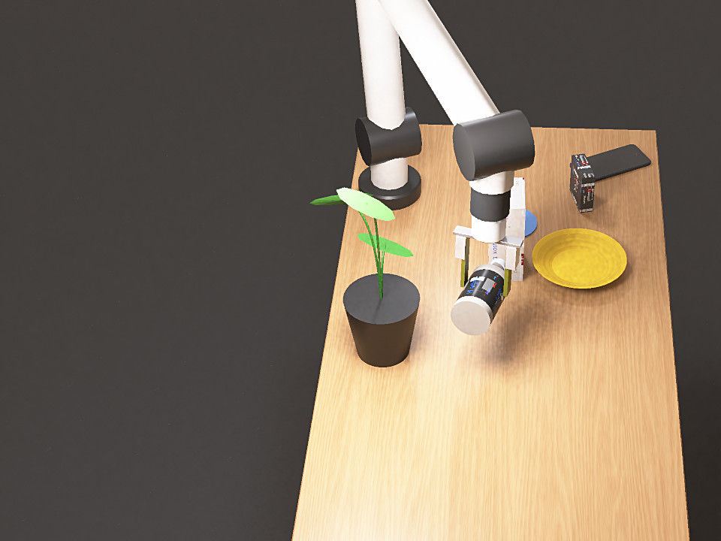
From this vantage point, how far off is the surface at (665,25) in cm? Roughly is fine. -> about 479 cm
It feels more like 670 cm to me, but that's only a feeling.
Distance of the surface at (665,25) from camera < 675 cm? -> yes
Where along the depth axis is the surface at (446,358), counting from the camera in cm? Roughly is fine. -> about 270 cm
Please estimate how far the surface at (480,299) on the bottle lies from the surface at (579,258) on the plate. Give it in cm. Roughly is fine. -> about 40 cm
